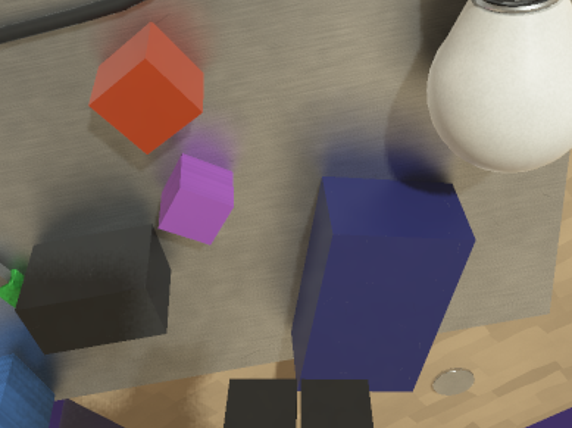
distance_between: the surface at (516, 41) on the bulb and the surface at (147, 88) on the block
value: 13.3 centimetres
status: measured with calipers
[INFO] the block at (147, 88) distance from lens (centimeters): 25.7
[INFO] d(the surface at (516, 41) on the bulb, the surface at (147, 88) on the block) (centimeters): 13.3
